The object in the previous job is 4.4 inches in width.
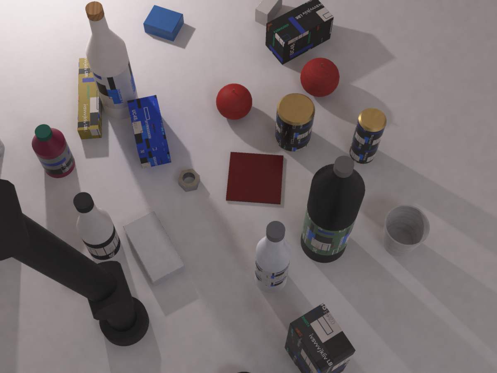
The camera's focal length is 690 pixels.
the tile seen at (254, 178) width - 4.2 inches
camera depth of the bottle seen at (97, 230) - 46 inches
